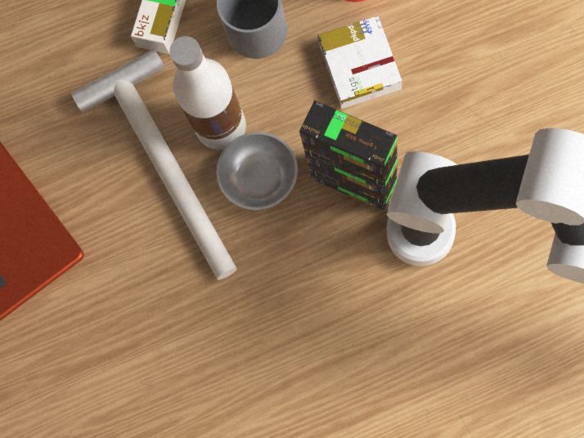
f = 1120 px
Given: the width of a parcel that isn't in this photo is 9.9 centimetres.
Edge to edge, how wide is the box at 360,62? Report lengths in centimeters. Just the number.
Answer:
7.6
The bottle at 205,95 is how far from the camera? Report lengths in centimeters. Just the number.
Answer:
116.4
